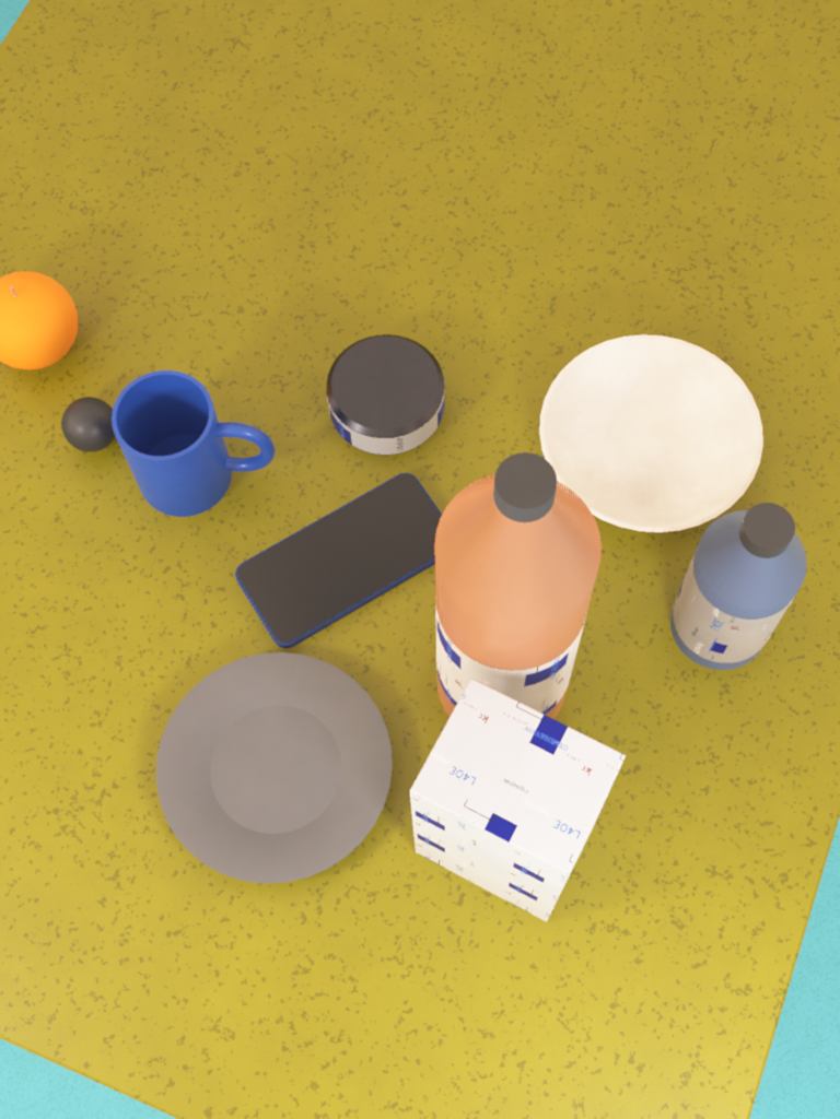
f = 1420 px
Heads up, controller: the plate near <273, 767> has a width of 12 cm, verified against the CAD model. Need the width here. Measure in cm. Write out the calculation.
Real span = 12.0 cm (your figure)
Answer: 12.0 cm
